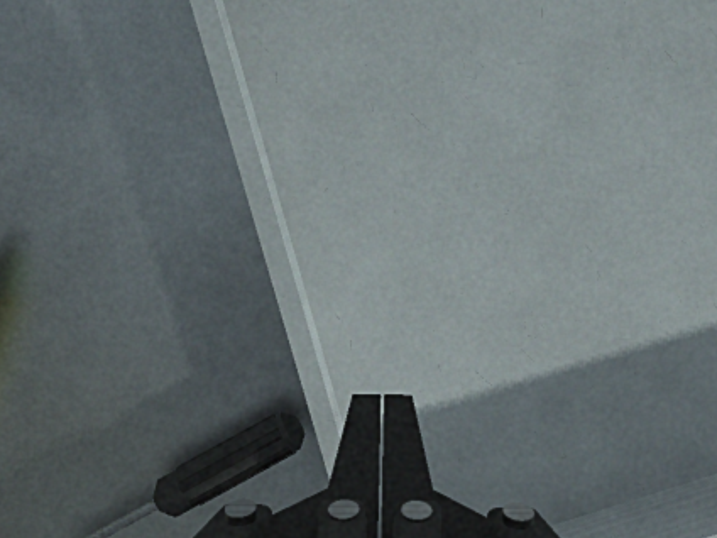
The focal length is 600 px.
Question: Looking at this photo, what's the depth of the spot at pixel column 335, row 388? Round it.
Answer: 19 cm.

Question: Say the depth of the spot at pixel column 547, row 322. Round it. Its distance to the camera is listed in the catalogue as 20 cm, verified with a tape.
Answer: 20 cm.

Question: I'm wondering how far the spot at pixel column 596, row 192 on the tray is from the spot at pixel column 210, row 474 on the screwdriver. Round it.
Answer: 16 cm.

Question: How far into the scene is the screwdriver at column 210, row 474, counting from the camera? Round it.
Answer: 19 cm.

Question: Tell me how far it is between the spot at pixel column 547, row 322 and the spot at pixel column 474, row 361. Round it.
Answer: 3 cm.

